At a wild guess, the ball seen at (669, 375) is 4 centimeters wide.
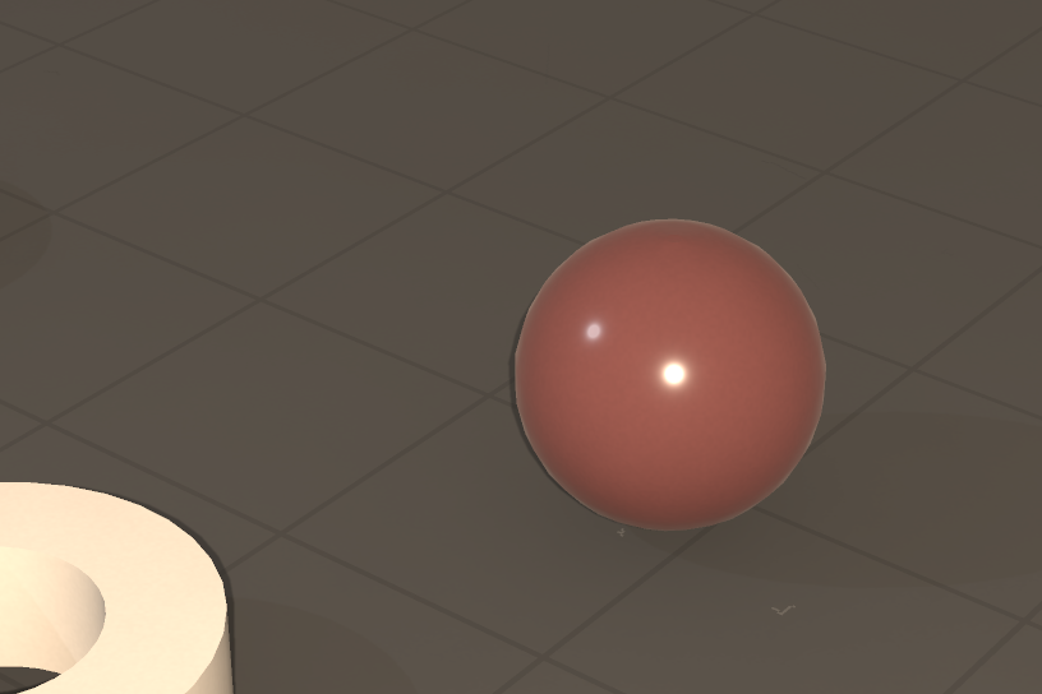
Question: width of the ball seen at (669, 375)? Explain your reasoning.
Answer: Distance from the camera ≈ 38.1 cm
Endpoints: (515, 375), (825, 375)
Apparent size = 825 - 515 = 310 px
Focal length ≈ 2830 px
Actual size = distance from the camera * apparent size / focal length = 38.1 * 310 / 2830 = 4.2 cm
